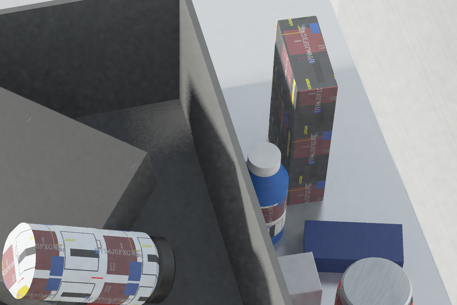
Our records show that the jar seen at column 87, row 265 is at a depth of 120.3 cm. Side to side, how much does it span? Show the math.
Distance from the camera ≈ 120.3 cm (given)
Edge pixels: (86, 302), (90, 228)
Size in the image = sqrt((90 - 86)^2 + (302 - 228)^2) = 74 px
Focal length ≈ 1500 px
Real size = distance from the camera * size in the image / focal length = 120.3 * 74 / 1500 = 5.9 cm
